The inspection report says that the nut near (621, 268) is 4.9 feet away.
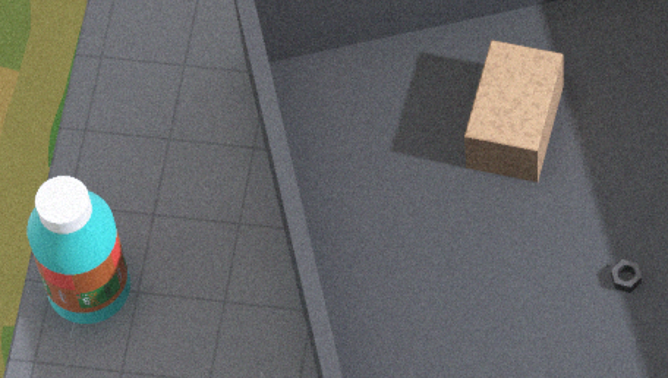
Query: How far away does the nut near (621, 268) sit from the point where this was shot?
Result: 4.9 feet
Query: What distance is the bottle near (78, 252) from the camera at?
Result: 4.8 feet
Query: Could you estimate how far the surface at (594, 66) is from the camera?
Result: 5.1 feet
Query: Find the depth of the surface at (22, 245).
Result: 7.6 feet
